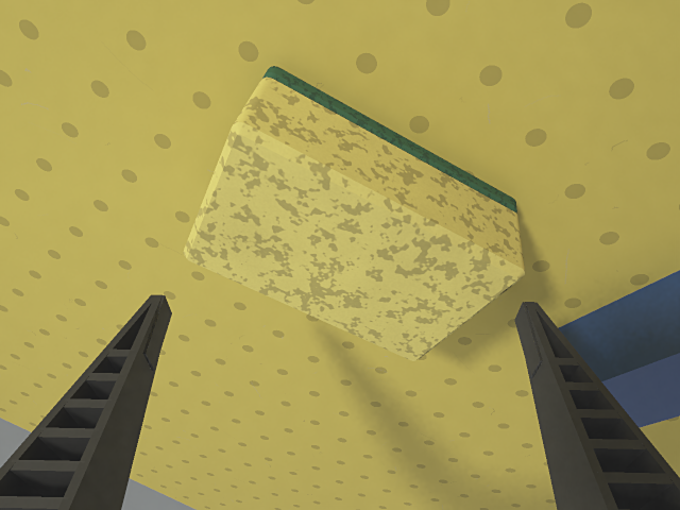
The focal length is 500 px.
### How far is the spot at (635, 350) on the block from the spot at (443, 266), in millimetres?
~79mm

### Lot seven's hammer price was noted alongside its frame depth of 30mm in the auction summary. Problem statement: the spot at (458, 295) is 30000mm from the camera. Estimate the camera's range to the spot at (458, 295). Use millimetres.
About 142mm, going by the photo. Is 30000mm a typo?

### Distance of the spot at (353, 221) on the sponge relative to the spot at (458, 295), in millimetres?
Approximately 39mm.

